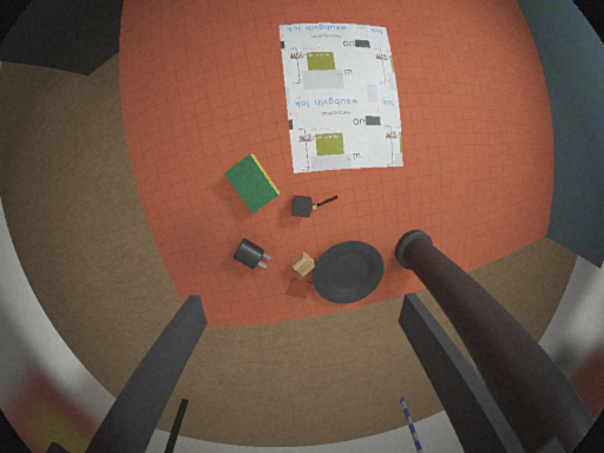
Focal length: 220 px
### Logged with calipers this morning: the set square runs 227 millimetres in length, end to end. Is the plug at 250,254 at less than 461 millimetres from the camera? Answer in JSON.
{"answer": true}

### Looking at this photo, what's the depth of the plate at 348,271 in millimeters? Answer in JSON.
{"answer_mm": 448}

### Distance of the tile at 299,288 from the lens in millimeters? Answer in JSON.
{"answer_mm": 459}

